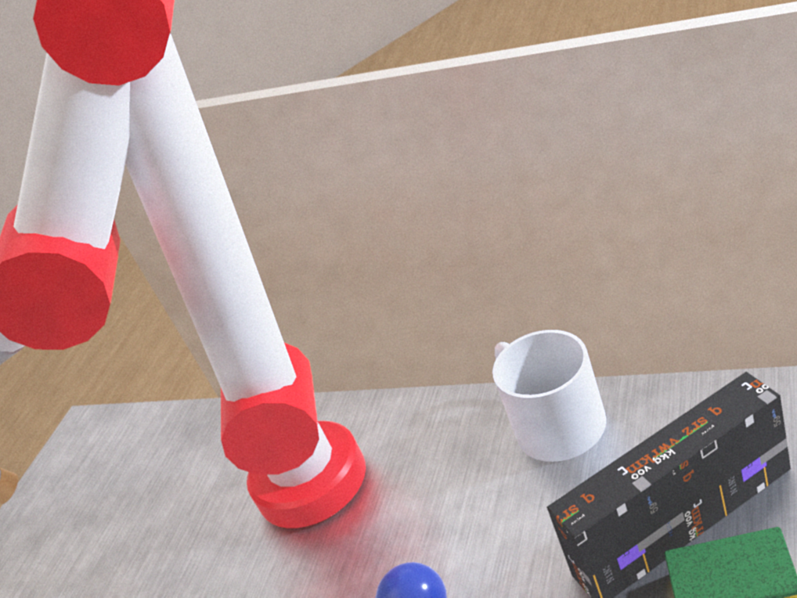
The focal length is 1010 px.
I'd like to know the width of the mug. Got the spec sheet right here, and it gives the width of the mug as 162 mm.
162 mm

